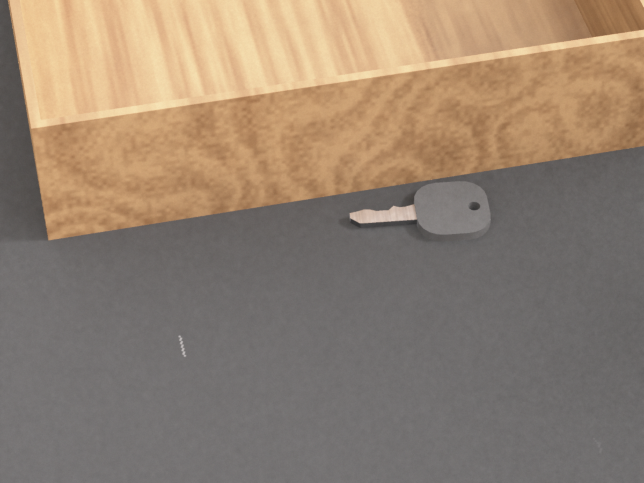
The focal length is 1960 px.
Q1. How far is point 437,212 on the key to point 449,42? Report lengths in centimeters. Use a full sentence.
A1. The Euclidean distance from point 437,212 on the key to point 449,42 measures 8.7 cm.

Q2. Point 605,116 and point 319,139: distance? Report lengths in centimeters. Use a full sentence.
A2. A string stretched from point 605,116 to point 319,139 would measure 9.7 cm.

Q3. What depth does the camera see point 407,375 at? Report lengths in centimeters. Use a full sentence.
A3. The distance between the lens and point 407,375 is 59.4 cm.

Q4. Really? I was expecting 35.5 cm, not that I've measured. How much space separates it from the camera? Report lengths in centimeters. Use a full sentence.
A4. The z-distance from the camera to point 407,375 is 59.4 cm.

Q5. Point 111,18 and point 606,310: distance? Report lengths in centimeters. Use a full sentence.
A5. Taking depth into account, point 111,18 and point 606,310 are 21.7 cm apart.

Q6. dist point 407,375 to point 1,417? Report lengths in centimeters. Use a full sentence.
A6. The distance from point 407,375 to point 1,417 is 12.3 cm.

